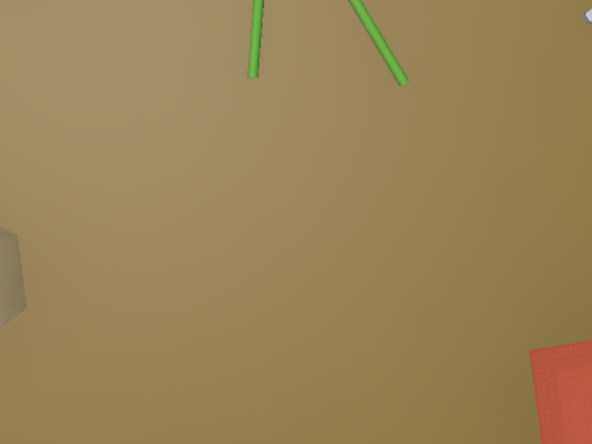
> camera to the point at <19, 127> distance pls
20.3 cm
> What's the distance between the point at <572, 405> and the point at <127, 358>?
12.7 cm
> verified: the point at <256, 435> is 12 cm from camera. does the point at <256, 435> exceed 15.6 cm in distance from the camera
Nope
